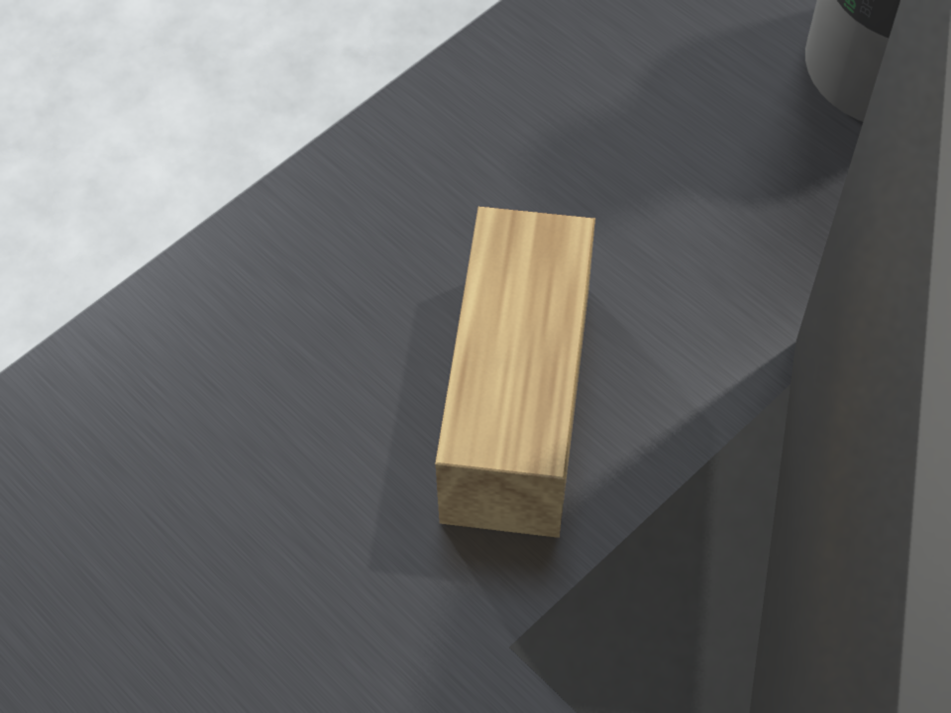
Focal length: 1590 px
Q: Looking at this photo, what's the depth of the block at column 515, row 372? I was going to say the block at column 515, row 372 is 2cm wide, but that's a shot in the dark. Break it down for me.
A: Real size ≈ 3.4 cm
Edges: (453, 363), (578, 378)
Apparent size = √((578 − 453)² + (378 − 363)²) = 126 px
Depth = focal length × real size / apparent size = 1590 × 3.4 / 126 = 42.9 cm
